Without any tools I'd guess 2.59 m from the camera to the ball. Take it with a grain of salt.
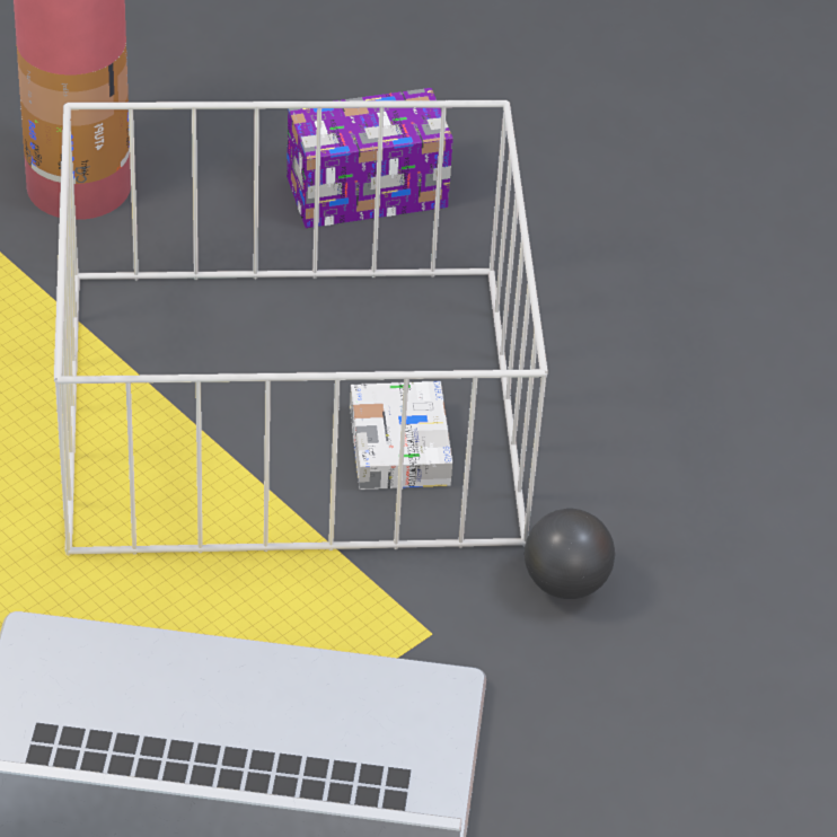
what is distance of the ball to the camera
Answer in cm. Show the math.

Real size ≈ 6.5 cm
Endpoints: (525, 553), (614, 553)
Size in the image = 614 − 525 = 89 px
Focal length ≈ 2760 px
Distance = focal length × real size / size in the image = 2760 × 6.5 / 89 = 201.6 cm
